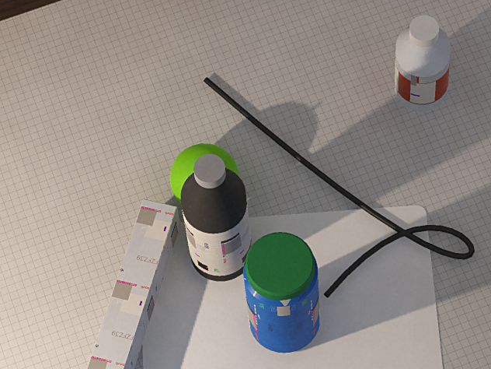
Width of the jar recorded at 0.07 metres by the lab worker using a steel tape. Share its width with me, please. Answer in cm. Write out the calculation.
Real span ~ 7.0 cm (given)
No estimate is needed, so the answer is 7.0 cm.
